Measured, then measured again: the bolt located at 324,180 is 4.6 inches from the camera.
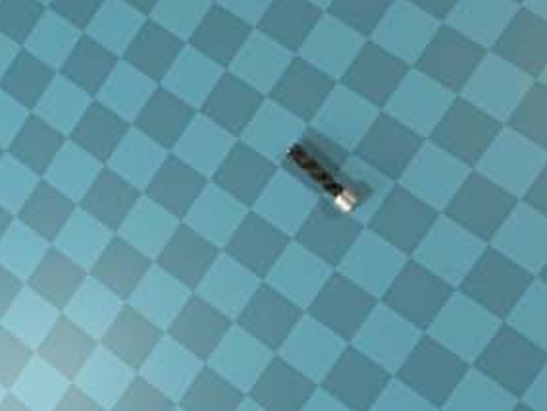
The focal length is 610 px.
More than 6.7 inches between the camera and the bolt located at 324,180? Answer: No.
